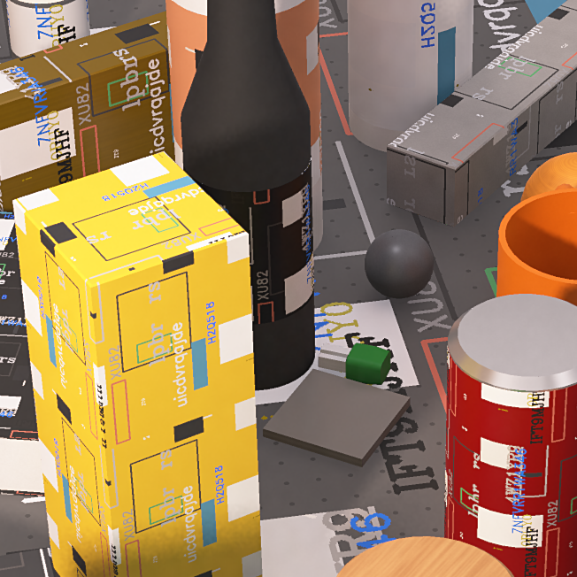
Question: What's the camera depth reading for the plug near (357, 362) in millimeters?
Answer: Around 1186 millimeters.

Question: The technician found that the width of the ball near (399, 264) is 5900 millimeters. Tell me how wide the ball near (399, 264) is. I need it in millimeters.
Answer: It looks closer to 34 millimeters, so I'd double-check that 5900 millimeters.

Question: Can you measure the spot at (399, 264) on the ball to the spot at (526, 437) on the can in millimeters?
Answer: Around 236 millimeters.

